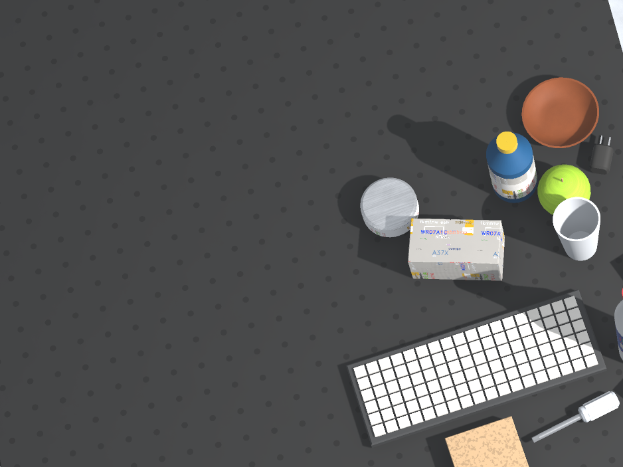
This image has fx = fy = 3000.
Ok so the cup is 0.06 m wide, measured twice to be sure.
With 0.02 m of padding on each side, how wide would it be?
0.1 m.
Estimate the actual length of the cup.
0.08 m.
